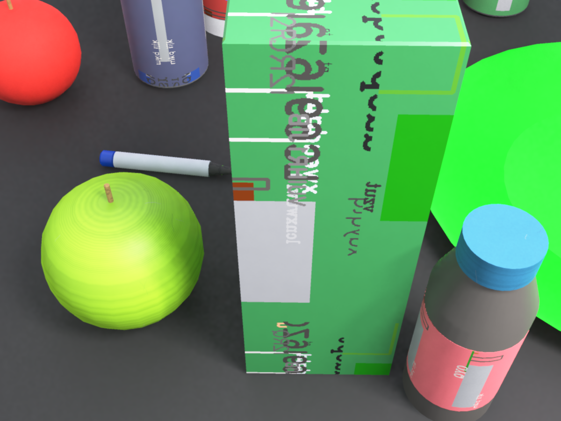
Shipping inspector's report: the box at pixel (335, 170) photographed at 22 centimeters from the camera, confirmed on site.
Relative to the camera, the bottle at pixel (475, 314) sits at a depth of 24.7 centimeters.
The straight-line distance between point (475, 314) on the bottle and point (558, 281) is 12.3 centimeters.
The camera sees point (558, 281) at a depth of 34.7 centimeters.
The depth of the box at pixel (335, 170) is 22 centimeters.
